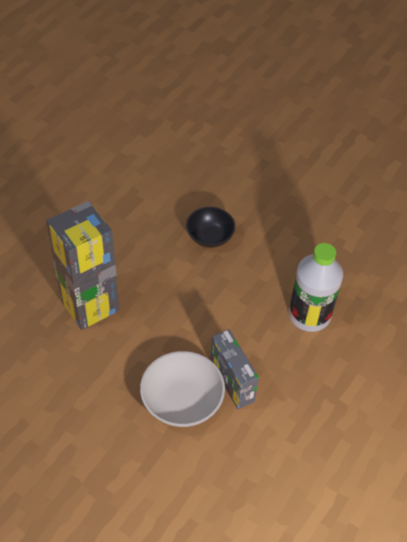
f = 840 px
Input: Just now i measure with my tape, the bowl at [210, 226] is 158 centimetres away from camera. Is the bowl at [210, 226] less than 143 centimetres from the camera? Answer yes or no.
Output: no
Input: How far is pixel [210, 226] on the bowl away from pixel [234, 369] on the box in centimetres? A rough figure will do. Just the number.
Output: 36
